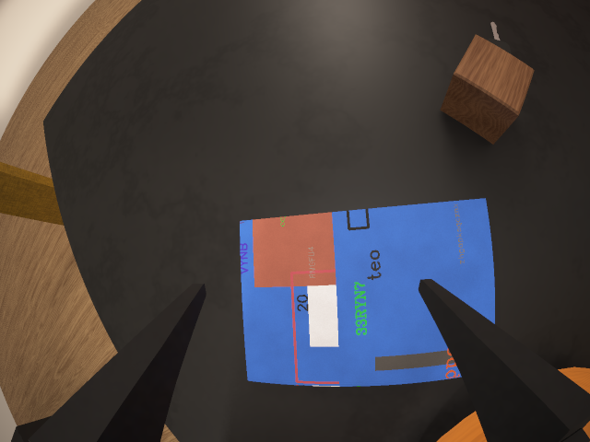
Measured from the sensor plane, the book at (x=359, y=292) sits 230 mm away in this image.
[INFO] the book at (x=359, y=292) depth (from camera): 230 mm
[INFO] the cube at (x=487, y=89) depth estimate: 176 mm
